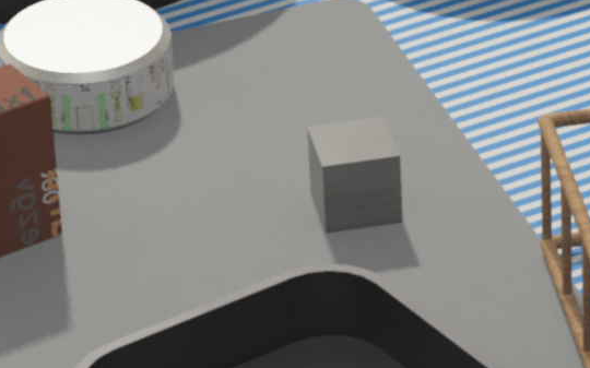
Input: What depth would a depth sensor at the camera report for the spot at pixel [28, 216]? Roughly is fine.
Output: About 209 cm
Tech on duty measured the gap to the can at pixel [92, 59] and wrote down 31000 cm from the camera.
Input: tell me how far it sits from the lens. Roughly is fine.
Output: 31000 cm can't be right. It looks like about 217 cm.
